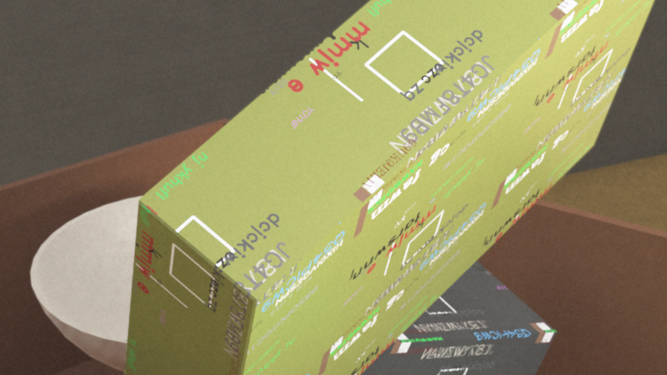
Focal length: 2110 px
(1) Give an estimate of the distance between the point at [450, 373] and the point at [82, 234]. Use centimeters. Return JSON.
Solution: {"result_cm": 24.9}
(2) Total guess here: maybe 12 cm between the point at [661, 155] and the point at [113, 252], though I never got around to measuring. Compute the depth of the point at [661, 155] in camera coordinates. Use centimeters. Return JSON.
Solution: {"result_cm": 397.2}
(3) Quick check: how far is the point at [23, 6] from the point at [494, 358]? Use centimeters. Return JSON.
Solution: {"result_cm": 240.2}
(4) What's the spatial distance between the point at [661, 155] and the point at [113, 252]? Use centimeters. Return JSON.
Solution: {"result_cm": 291}
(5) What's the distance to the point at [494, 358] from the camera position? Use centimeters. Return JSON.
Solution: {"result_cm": 101.7}
